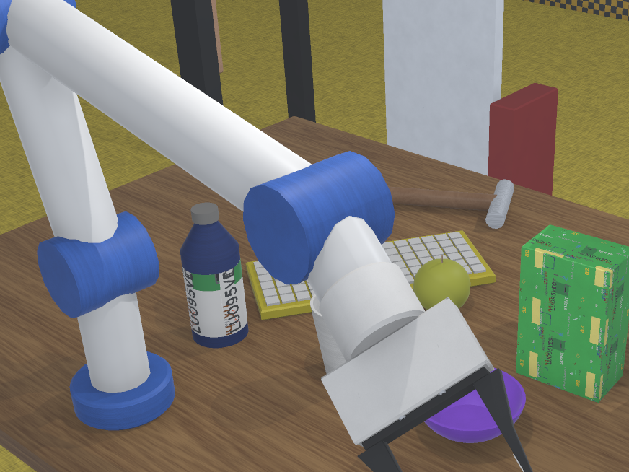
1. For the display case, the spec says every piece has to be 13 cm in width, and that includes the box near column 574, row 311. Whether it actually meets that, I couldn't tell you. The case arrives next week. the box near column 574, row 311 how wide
Around 11.5 cm
